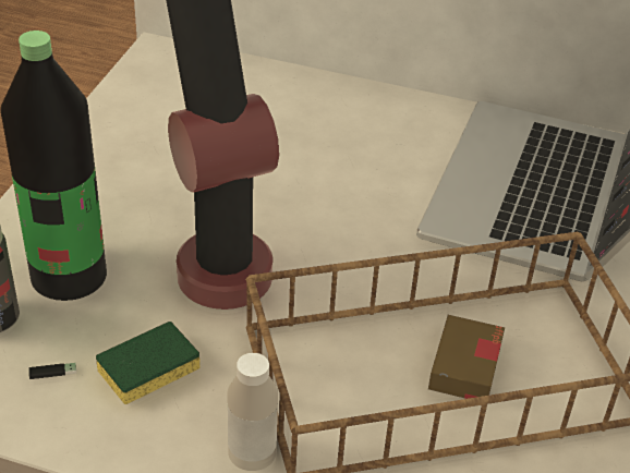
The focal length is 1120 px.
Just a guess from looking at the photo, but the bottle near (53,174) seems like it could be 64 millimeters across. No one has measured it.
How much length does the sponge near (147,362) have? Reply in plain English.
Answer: I'd put the sponge near (147,362) at 98 millimeters.
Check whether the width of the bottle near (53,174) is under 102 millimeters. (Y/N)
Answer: Y
